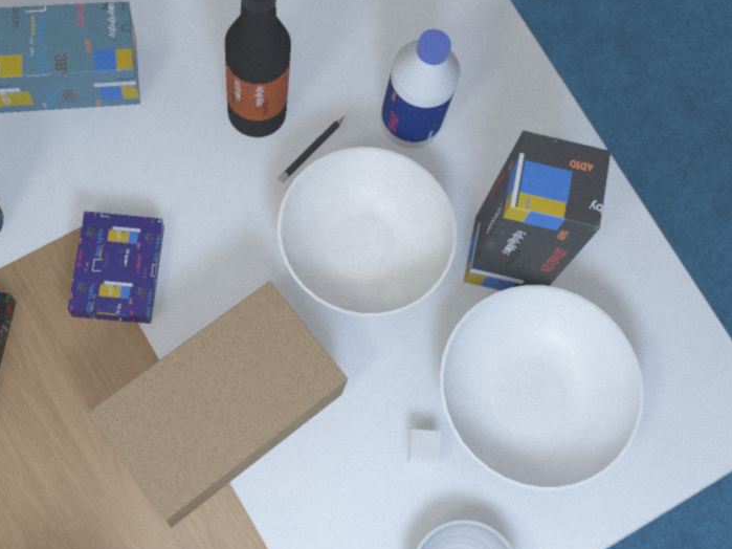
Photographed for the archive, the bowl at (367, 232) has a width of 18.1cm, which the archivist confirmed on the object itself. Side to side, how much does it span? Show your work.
Physical size ≈ 18.1 cm, as given
No estimate is needed, so the answer is 18.1 cm.
